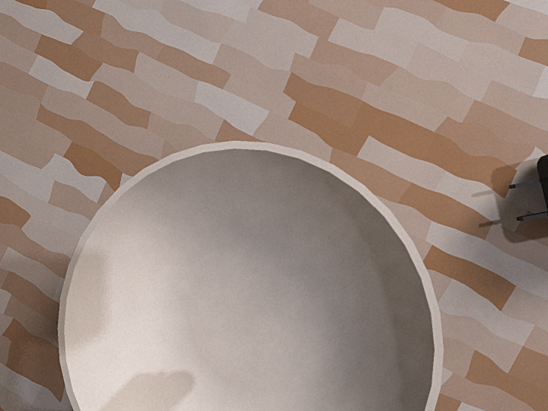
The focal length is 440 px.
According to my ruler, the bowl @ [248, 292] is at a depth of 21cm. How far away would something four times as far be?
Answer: 84cm
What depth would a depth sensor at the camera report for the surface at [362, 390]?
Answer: Roughly 19cm
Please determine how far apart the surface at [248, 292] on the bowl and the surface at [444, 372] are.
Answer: Roughly 9.5cm
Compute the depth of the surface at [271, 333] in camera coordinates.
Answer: Roughly 20.7cm
